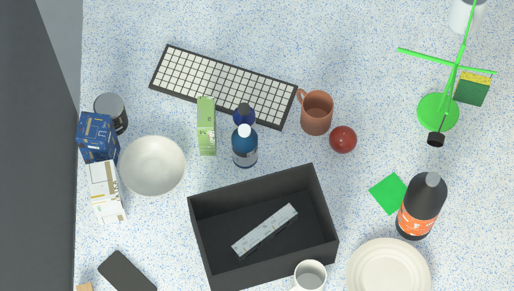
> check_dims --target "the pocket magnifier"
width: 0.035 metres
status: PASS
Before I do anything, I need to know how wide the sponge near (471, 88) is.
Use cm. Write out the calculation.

Depth ≈ 246.5 cm
Opposite edges: (456, 85), (487, 92)
Size in pixels = √((487 - 456)² + (92 - 85)²) = 32 px
Focal length ≈ 1060 px
True size = depth · size in pixels / focal length = 246.5 · 32 / 1060 = 7.4 cm
